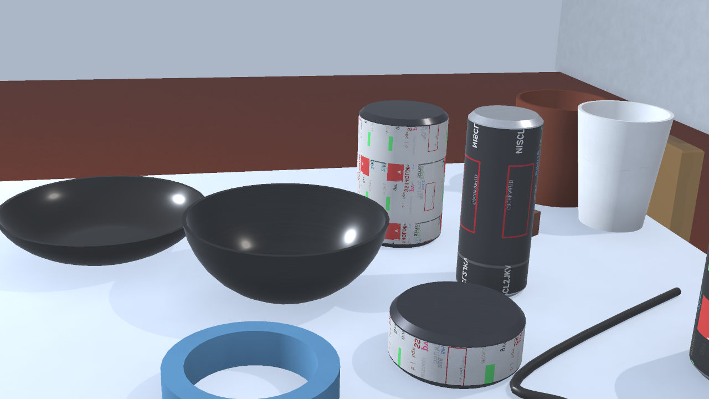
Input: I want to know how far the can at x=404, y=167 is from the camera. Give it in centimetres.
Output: Roughly 70 cm.
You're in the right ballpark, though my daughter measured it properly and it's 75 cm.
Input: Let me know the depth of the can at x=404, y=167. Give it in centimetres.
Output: 75 cm.
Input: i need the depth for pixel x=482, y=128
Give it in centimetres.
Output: Roughly 65 cm.
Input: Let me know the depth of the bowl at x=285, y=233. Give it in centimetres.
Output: Roughly 75 cm.
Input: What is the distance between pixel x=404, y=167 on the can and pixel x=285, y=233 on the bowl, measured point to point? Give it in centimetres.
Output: Roughly 12 cm.
